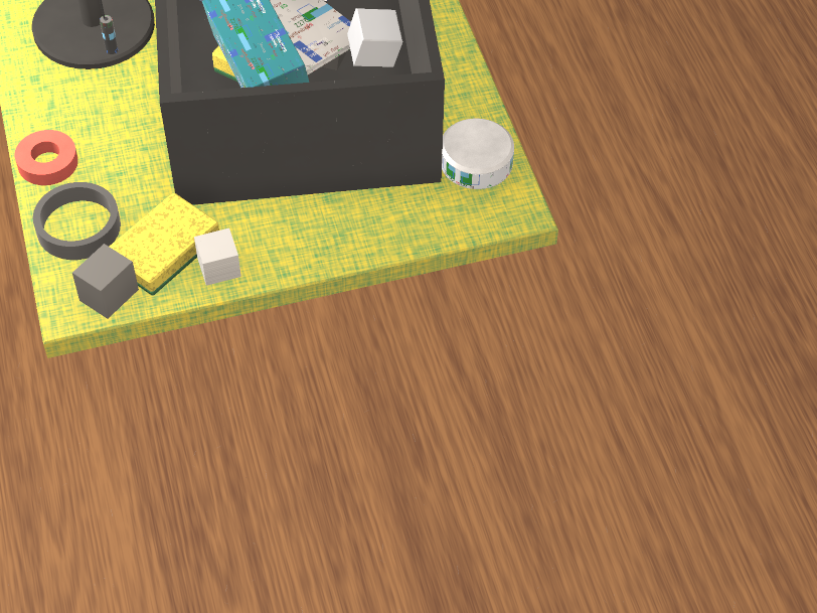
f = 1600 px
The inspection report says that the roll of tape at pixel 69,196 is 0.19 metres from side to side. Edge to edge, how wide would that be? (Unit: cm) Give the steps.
Actual span: about 19.0 cm, as given
No estimate is needed, so the answer is 19.0 cm.
